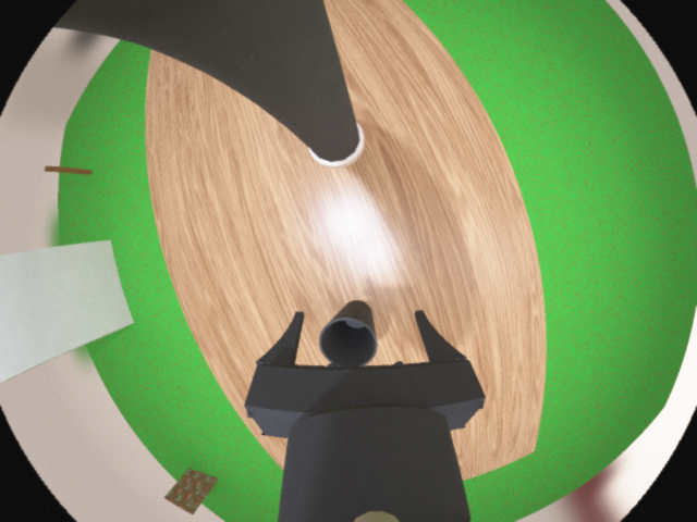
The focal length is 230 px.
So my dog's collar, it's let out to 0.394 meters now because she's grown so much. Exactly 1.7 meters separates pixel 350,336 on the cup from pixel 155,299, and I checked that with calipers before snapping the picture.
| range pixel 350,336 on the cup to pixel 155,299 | 1.7 meters |
